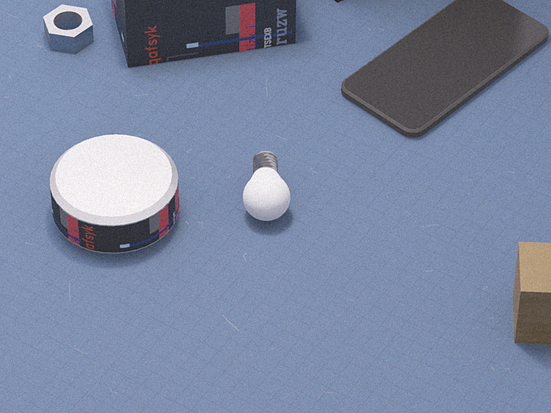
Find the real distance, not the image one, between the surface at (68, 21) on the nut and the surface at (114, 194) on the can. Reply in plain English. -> As the crow flies, the surface at (68, 21) on the nut to the surface at (114, 194) on the can is 21 cm.
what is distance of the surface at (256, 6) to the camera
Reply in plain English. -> The z-distance from the camera to the surface at (256, 6) is 166 cm.
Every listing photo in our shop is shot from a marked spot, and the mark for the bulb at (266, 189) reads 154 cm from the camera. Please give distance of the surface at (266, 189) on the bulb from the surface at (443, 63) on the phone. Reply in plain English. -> The distance from the surface at (266, 189) on the bulb to the surface at (443, 63) on the phone is 20 cm.
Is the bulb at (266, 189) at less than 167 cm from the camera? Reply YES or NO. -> YES
